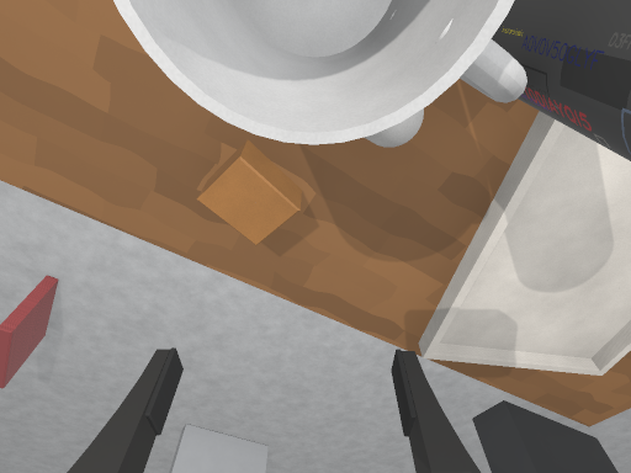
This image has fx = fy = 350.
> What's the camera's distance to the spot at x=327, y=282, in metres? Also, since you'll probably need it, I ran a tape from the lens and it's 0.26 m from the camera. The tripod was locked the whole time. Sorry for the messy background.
0.26
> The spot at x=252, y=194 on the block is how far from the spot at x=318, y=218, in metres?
0.055
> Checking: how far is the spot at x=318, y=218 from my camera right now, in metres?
0.227
